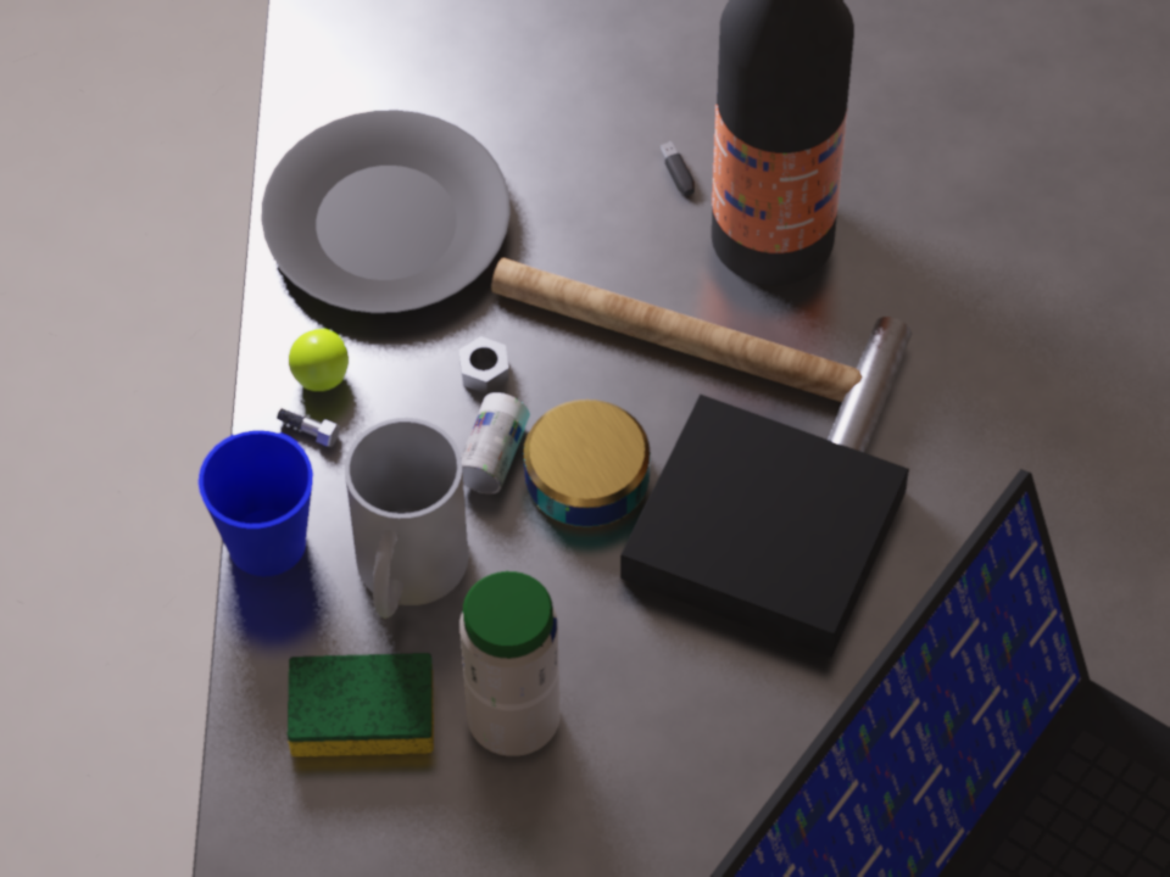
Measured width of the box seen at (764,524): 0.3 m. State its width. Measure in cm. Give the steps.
Physical span = 30.0 cm (from the question)
There's nothing to calculate: the width is 30.0 cm.
